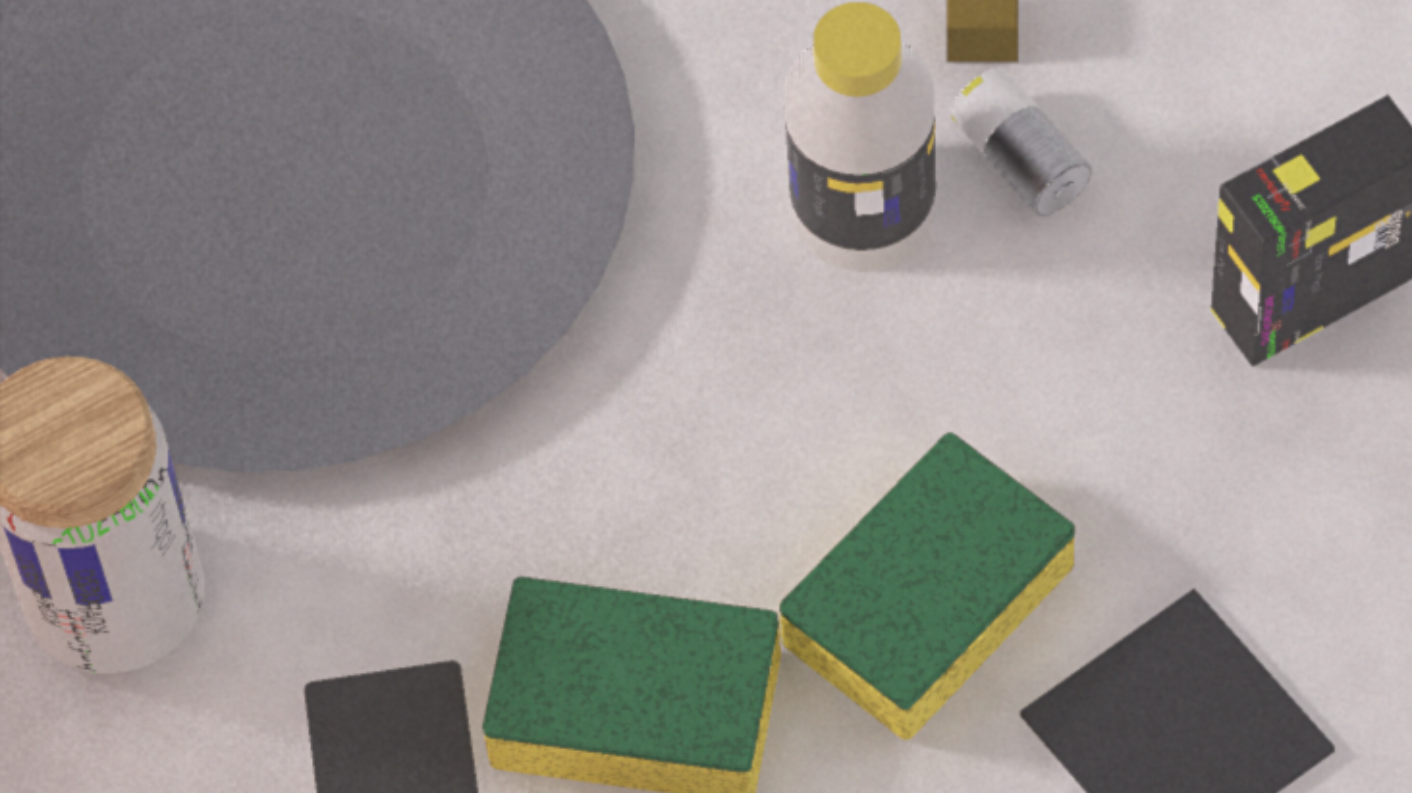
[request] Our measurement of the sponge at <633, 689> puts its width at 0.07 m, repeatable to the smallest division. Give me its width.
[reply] 0.07 m
